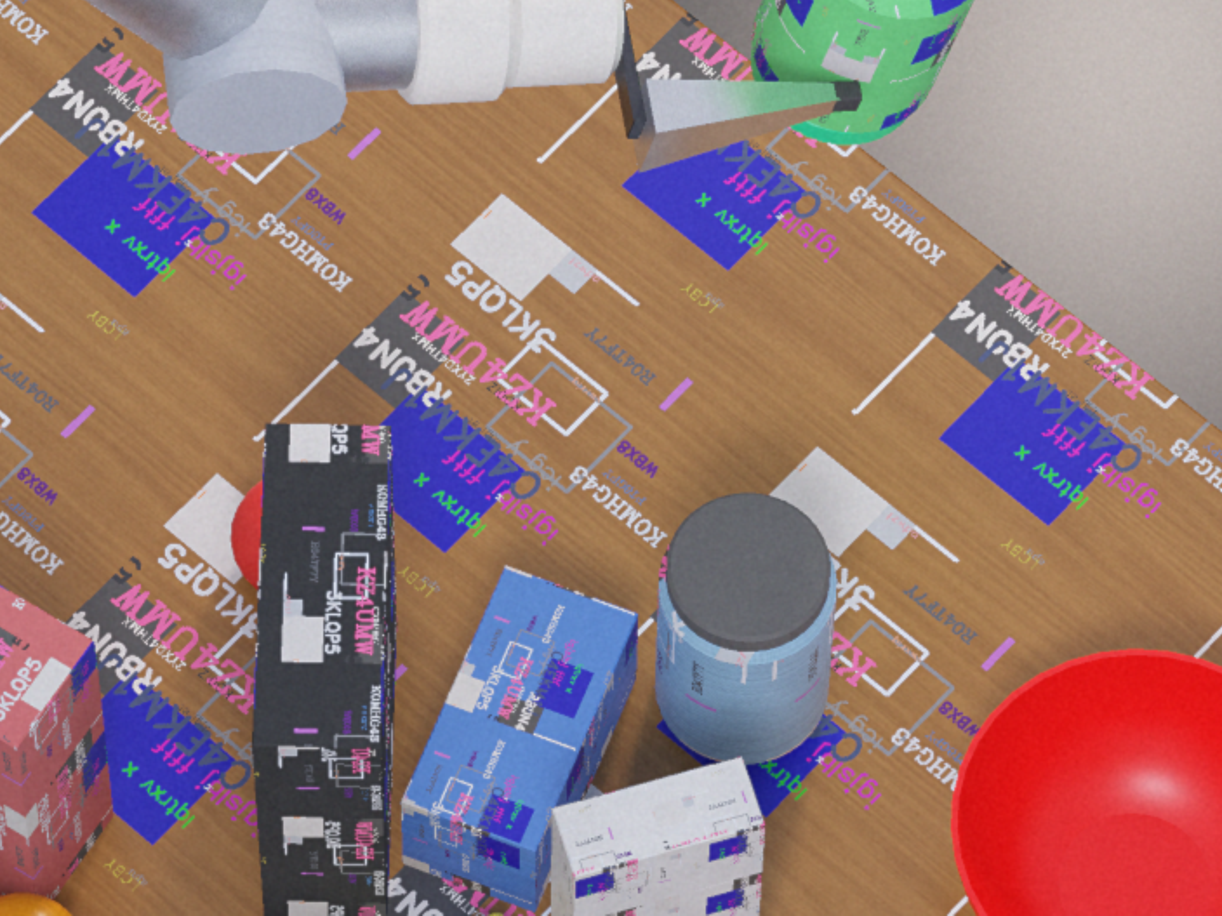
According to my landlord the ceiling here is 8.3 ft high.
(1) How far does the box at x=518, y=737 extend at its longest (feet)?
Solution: roughly 0.5 ft
